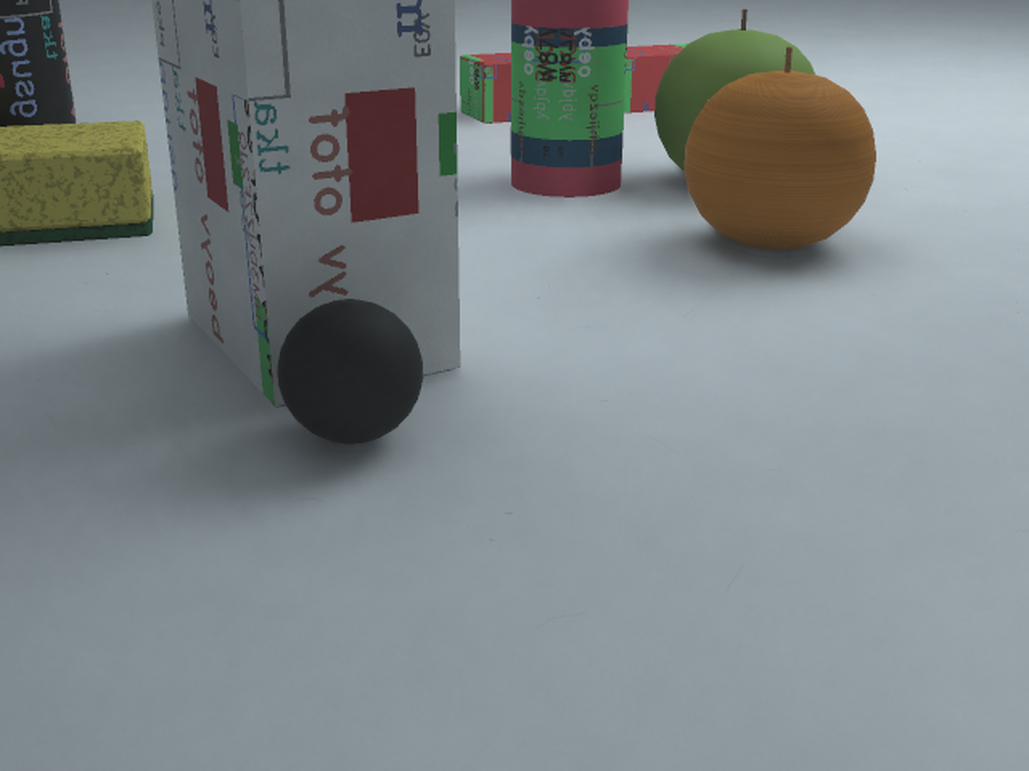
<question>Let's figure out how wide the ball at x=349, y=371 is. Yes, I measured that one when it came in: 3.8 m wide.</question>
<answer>I think there's been a mix-up: it looks like 3.8 centimetres, not 3.8 m.</answer>
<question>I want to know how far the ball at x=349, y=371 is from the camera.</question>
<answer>29.6 centimetres.</answer>
